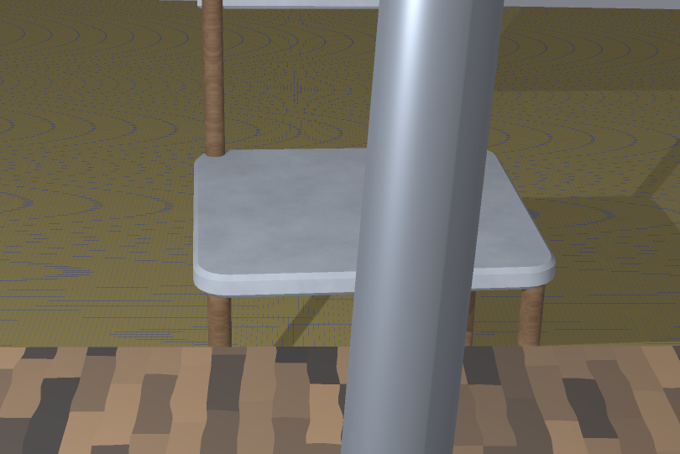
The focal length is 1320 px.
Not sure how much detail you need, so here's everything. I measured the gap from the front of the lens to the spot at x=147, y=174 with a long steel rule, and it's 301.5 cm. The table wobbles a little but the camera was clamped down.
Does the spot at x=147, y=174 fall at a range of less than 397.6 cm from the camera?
Yes
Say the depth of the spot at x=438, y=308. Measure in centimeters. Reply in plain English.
Relative to the camera, the spot at x=438, y=308 sits at a depth of 46.3 cm.
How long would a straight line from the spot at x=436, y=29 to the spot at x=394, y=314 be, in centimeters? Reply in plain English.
Measured point to point, the spot at x=436, y=29 and the spot at x=394, y=314 are 10.2 cm apart.
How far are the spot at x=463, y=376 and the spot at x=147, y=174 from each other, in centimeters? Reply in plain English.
From the spot at x=463, y=376 to the spot at x=147, y=174 it is 209.7 cm.
